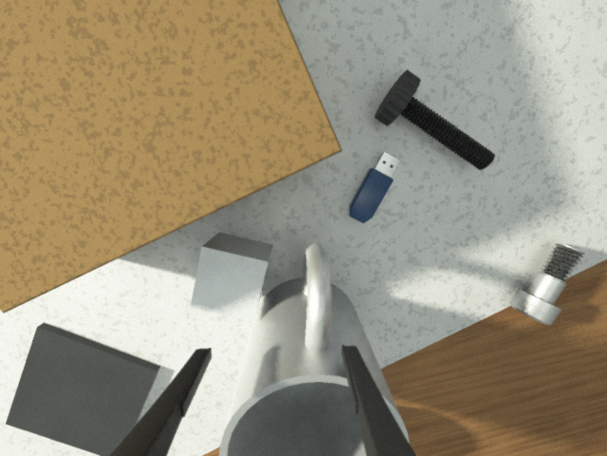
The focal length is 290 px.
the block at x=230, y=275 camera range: 0.159 metres
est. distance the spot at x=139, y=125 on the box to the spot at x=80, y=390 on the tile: 0.206 metres
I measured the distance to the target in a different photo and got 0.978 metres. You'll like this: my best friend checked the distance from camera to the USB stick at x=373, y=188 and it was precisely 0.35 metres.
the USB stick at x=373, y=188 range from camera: 0.35 metres
